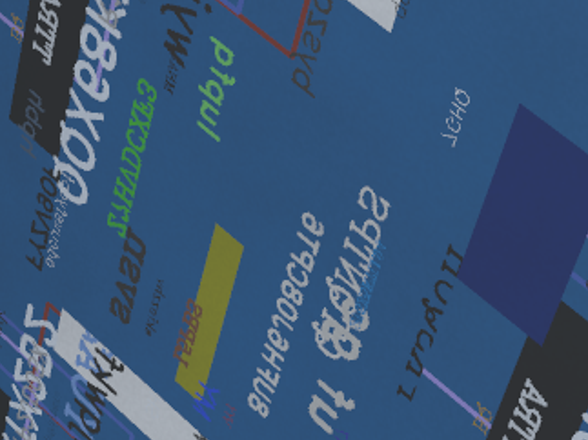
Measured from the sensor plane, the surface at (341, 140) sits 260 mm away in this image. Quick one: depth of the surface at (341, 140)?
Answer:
260 mm from the camera.
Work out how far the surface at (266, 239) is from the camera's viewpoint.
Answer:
The depth is 275 mm.
